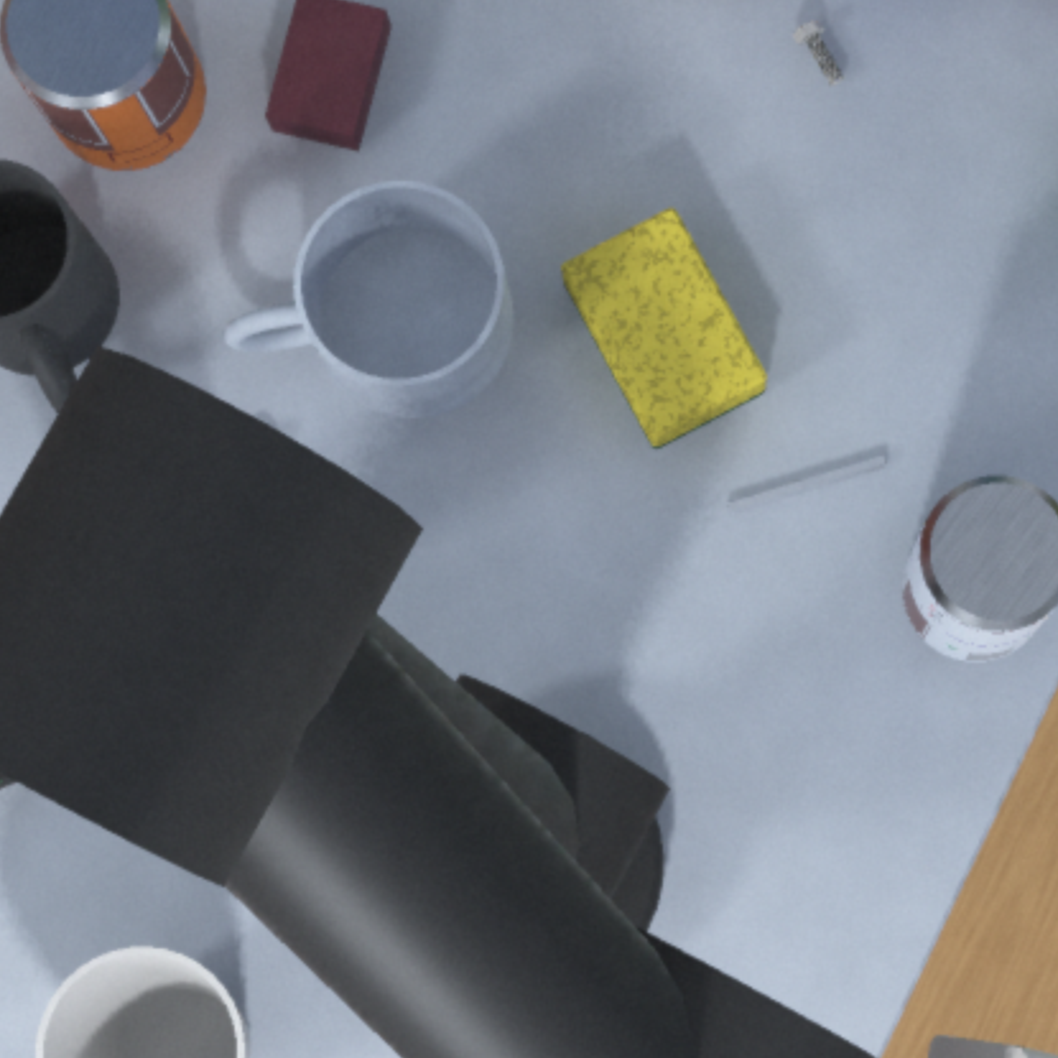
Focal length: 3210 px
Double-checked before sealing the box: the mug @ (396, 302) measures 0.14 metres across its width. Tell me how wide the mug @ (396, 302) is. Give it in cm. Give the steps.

True size ≈ 14.0 cm (as stated)
So the width is 14.0 cm.
